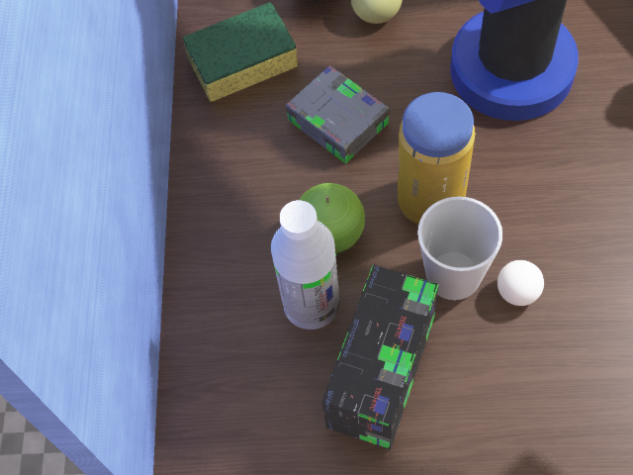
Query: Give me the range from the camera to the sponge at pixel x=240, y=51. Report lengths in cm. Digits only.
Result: 104.6
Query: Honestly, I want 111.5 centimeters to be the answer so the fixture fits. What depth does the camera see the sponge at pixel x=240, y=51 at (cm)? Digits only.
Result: 104.6
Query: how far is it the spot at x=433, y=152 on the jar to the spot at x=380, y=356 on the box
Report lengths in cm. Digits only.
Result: 18.3
